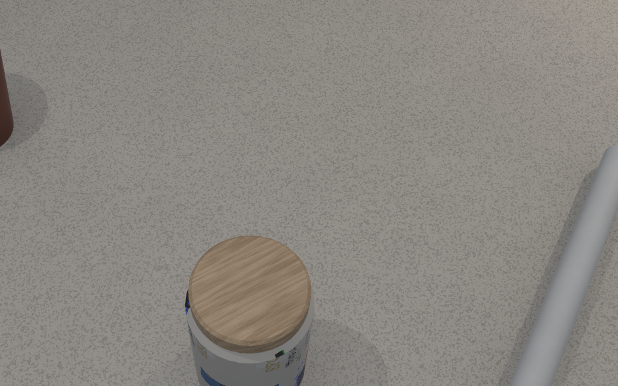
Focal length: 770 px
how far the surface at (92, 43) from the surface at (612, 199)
Somewhere around 45.3 cm.
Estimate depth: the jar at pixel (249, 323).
Depth: 41.6 cm.
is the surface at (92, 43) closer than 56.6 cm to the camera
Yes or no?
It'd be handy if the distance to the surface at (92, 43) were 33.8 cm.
no
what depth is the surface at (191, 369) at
Roughly 52.4 cm from the viewpoint.
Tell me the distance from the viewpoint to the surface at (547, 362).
Maybe 51.6 cm.
